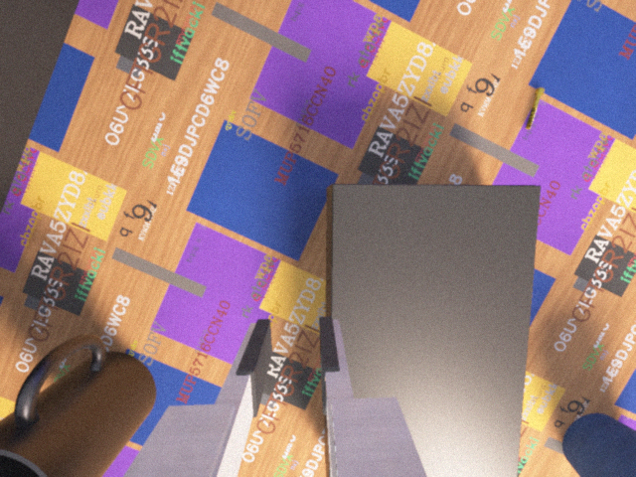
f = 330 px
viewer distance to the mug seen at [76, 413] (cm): 21
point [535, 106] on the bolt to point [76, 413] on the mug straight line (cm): 40
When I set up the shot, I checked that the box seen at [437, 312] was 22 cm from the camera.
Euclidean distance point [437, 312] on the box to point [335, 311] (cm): 7
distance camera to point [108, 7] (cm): 26
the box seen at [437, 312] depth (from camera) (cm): 22
